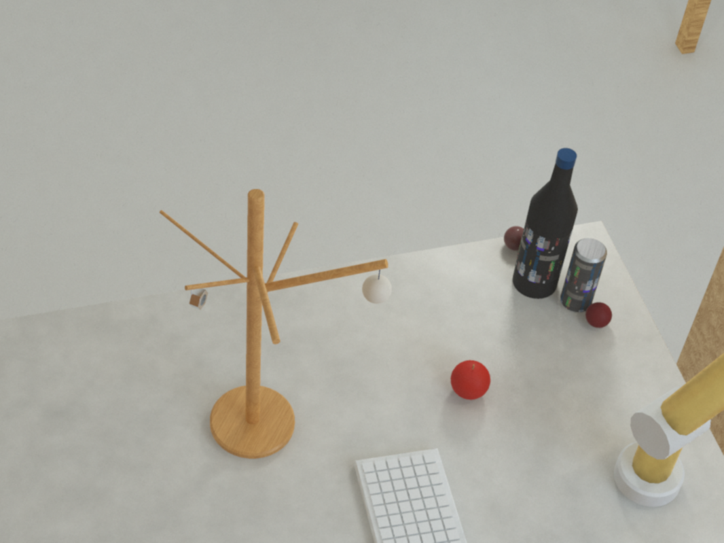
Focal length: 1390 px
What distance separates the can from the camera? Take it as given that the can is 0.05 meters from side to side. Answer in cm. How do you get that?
Actual size = 5.0 cm (your figure)
Endpoints: (567, 270), (599, 279)
Size in pixels = sqrt((599 - 567)**2 + (279 - 270)**2) = 33 px
Distance = focal length * actual size / size in pixels = 1390 * 5.0 / 33 = 210.6 cm
